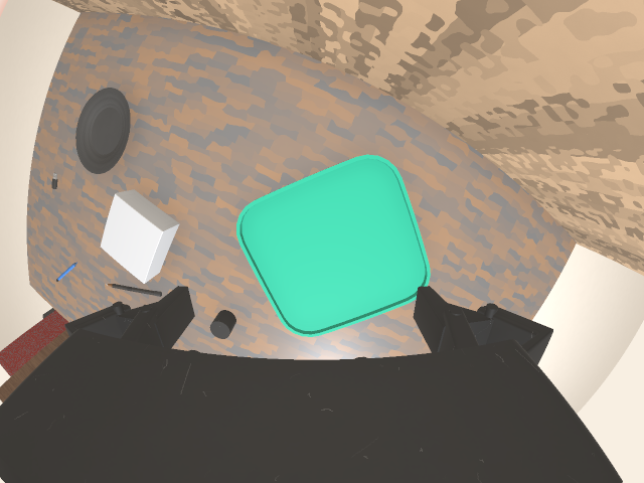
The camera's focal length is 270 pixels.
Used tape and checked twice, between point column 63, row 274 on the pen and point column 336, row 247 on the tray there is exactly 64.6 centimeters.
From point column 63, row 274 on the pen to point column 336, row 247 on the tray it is 64.6 centimeters.
